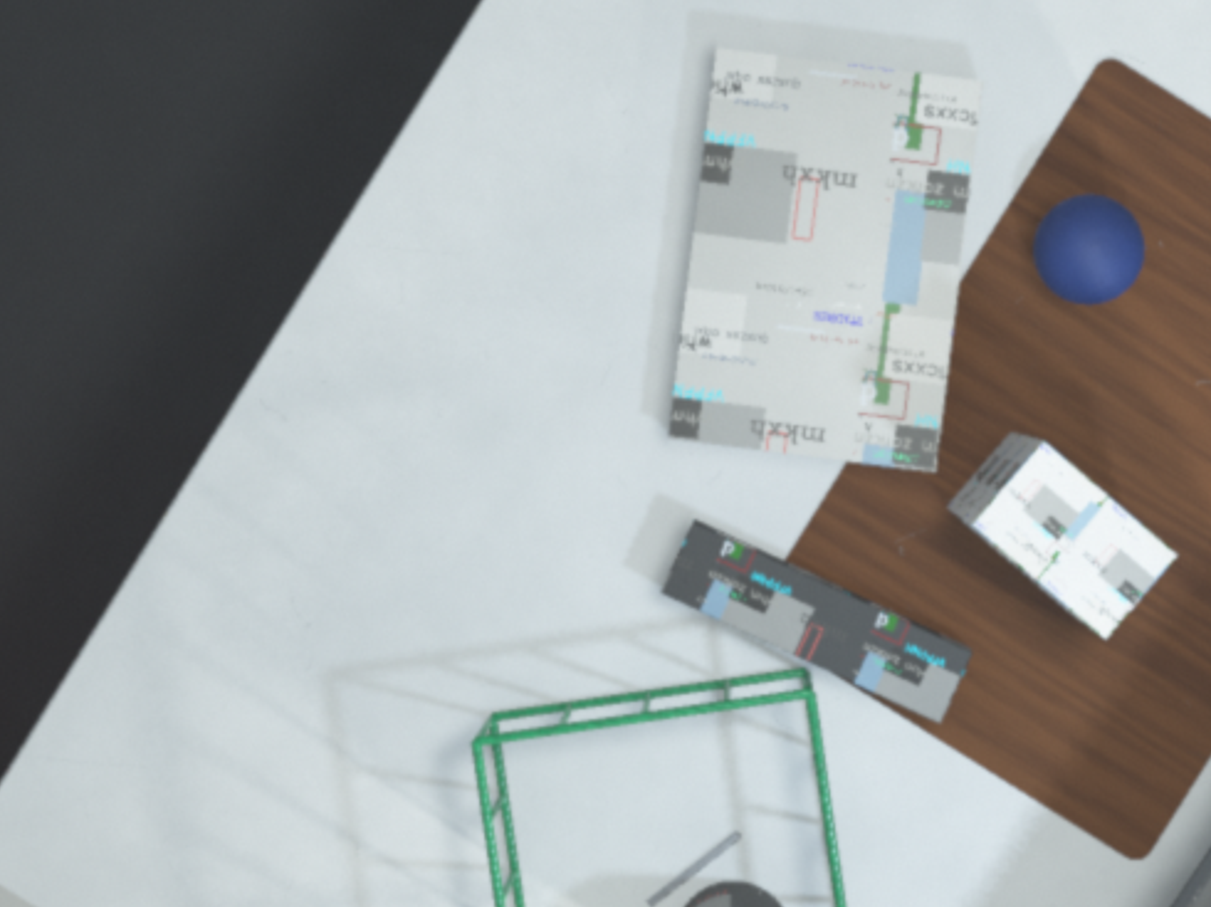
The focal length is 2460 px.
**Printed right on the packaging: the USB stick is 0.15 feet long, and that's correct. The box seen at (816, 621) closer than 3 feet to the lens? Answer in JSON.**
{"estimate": false}

